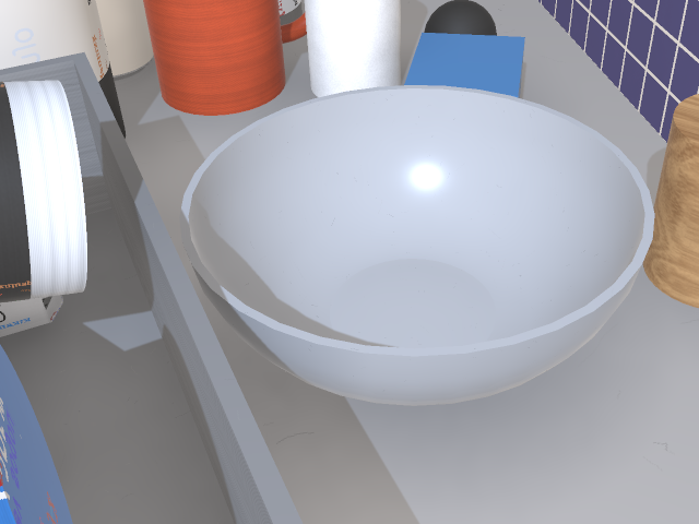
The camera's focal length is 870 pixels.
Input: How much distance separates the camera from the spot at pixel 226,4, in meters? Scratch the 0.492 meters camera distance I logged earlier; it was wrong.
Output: ~0.428 meters
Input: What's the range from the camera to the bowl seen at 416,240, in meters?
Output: ~0.36 meters
